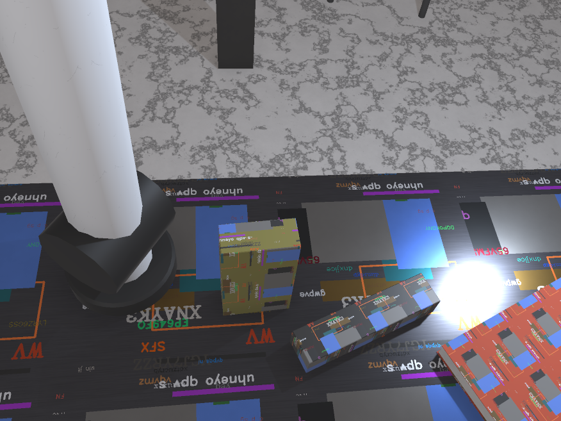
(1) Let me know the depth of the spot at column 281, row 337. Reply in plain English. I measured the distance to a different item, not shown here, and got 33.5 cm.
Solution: Somewhere near 72.8 cm.
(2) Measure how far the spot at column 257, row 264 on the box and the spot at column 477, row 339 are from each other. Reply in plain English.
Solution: approx 31.5 cm
